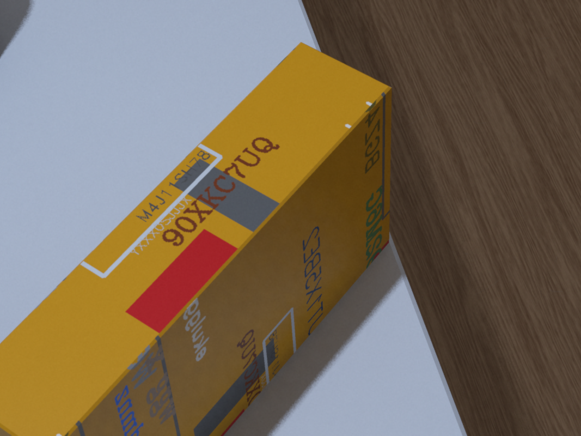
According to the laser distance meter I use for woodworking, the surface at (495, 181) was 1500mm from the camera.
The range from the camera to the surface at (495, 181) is 1500mm.
